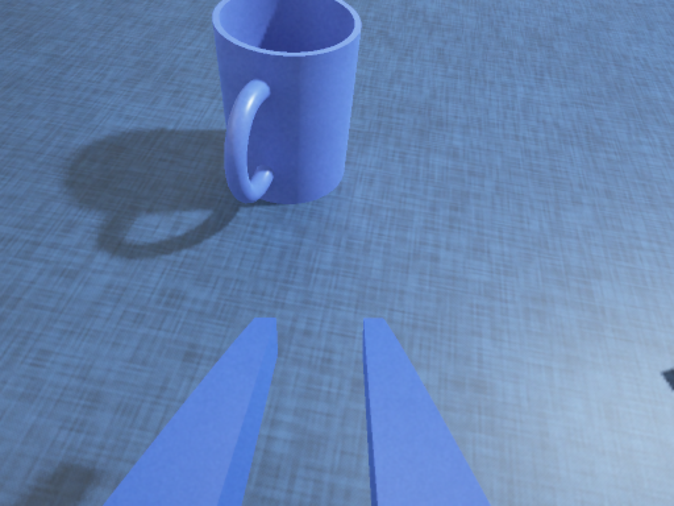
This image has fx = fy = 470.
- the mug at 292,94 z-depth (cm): 21
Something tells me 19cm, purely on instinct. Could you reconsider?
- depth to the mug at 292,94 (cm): 21
